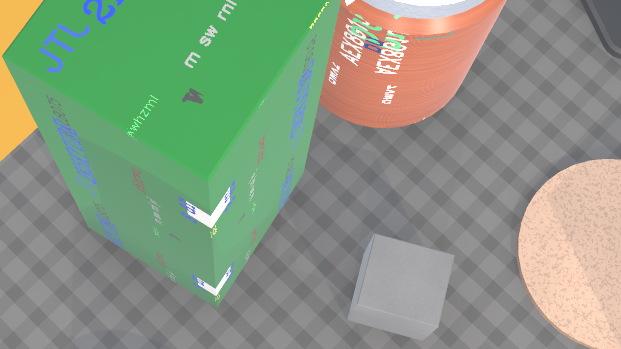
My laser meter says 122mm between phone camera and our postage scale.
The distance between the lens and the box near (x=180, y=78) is 316mm.
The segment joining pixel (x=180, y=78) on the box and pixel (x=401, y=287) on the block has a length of 187mm.
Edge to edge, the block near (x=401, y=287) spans 37mm.
